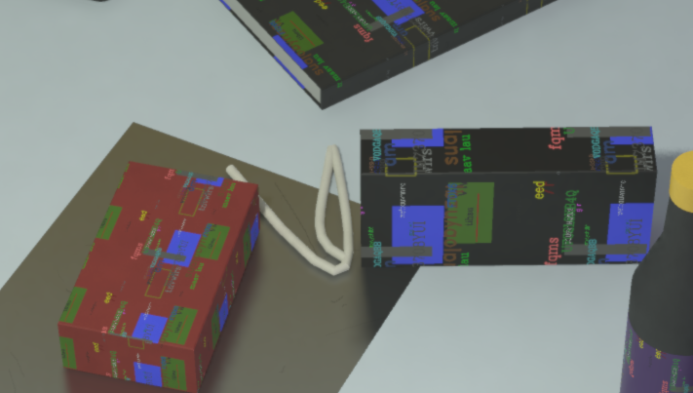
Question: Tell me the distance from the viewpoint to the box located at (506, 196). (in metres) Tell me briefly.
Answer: 1.61 metres from the camera.

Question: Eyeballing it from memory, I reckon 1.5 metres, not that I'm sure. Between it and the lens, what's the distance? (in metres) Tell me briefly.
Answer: 1.61 metres or so.

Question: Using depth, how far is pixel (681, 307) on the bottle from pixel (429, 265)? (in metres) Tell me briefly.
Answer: Looks like 0.26 metres.

